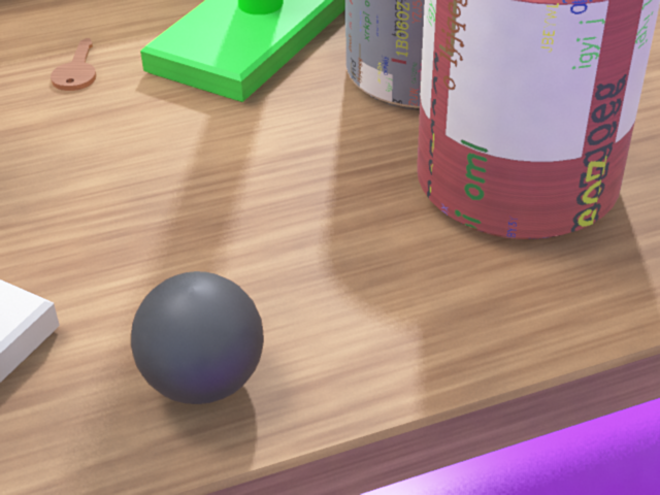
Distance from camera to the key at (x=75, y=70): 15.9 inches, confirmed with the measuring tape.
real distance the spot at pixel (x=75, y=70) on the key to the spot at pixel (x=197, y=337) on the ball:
7.2 inches
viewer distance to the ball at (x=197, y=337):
10.2 inches
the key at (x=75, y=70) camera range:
15.9 inches
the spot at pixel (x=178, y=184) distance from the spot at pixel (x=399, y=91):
3.4 inches
